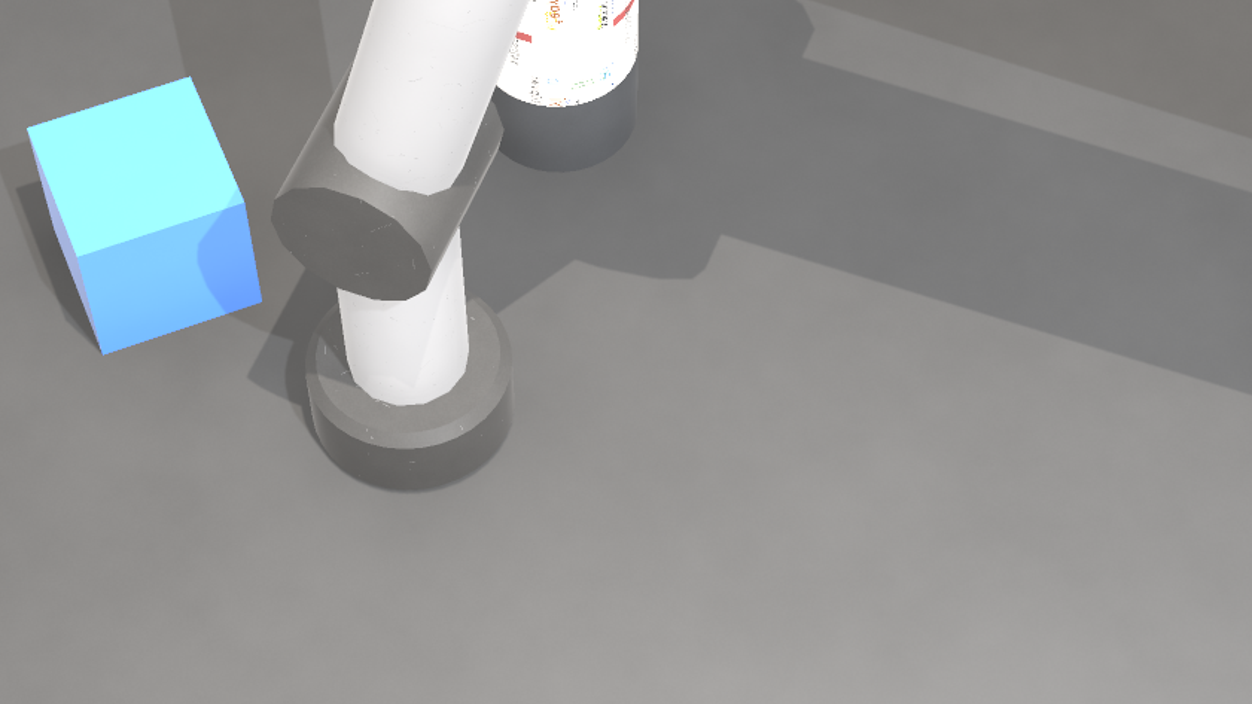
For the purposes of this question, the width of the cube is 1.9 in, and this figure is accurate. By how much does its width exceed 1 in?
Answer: Going by the figure you gave, it's 0.9 in.
